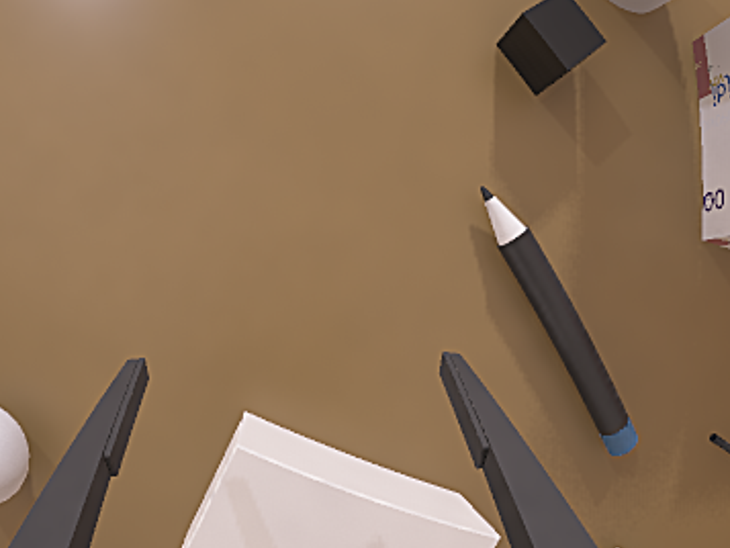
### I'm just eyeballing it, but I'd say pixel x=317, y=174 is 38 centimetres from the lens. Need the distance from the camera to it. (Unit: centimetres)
roughly 19.8 centimetres

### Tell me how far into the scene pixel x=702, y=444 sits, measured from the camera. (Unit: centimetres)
roughly 22.7 centimetres

